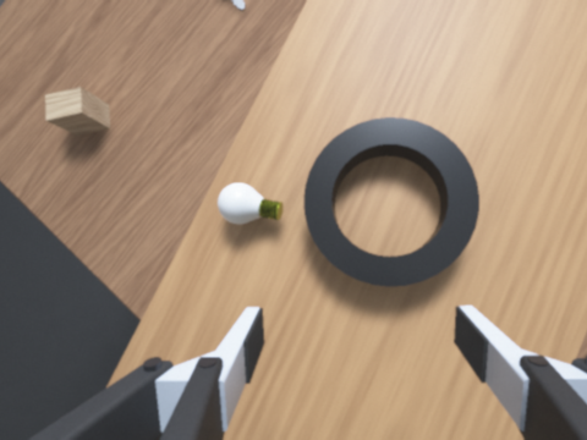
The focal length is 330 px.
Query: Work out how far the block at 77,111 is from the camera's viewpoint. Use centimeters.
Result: ~27 cm
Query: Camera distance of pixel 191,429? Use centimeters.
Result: ~7 cm
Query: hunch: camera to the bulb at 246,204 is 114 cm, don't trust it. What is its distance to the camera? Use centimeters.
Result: ~24 cm
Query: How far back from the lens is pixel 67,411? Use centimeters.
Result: ~109 cm
